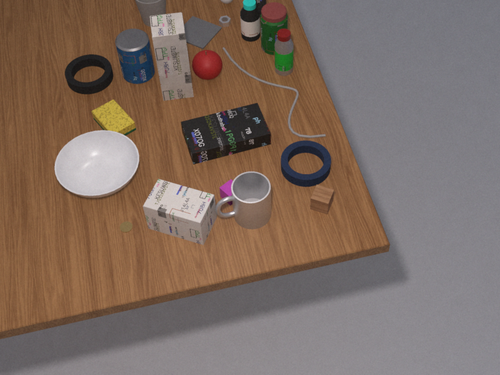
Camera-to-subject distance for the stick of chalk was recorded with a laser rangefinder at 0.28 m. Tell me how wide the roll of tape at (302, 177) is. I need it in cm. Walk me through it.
Distance ≈ 157.9 cm
Edges: (280, 163), (330, 163)
Apparent size = 330 − 280 = 50 px
Focal length ≈ 760 px
Actual size = distance × apparent size / focal length = 157.9 × 50 / 760 = 10.4 cm
